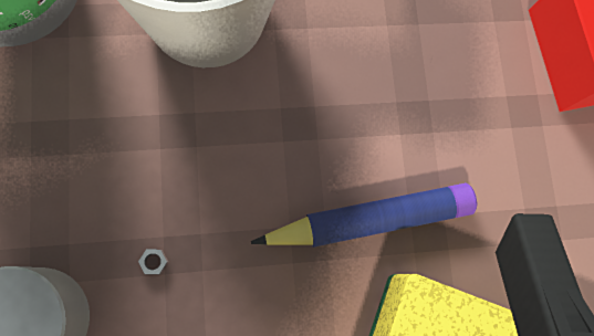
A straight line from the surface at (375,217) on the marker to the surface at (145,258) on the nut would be 9.3 cm long.
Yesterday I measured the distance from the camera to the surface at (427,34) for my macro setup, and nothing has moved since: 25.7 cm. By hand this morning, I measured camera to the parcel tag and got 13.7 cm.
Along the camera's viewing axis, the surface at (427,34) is 25.7 cm out.
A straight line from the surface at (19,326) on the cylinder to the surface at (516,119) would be 21.7 cm long.
